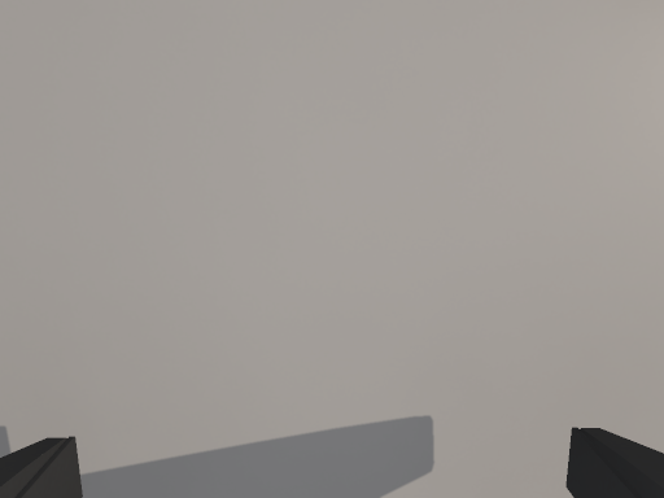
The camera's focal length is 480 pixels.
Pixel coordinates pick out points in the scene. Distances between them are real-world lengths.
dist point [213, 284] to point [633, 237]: 8.6 cm.
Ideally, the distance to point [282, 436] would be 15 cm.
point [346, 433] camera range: 10.3 cm.
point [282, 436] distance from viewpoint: 10.2 cm.
